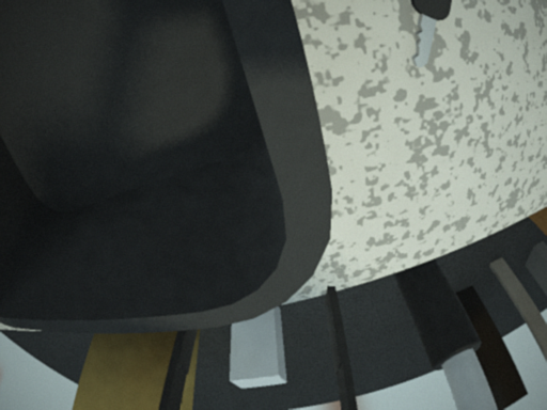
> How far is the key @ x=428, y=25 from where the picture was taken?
85mm
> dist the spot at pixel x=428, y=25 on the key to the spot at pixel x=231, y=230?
117mm
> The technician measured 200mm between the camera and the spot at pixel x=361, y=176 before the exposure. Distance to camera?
200mm
